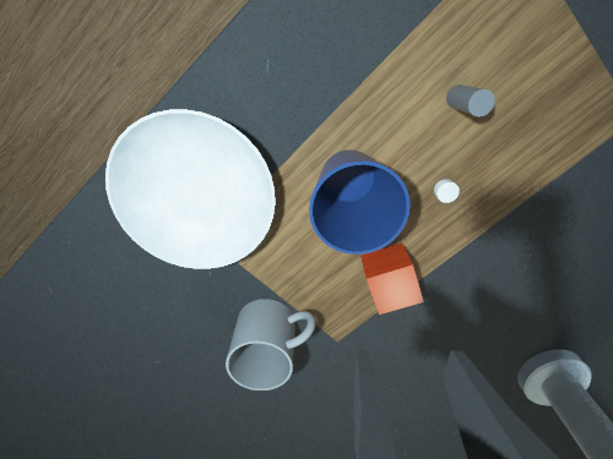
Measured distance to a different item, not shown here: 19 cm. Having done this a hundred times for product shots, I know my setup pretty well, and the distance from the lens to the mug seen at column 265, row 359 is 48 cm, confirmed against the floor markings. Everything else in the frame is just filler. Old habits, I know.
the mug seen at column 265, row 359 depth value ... 48 cm
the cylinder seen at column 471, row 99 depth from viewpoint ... 31.5 cm
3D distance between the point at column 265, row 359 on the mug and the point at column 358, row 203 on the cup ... 24.1 cm
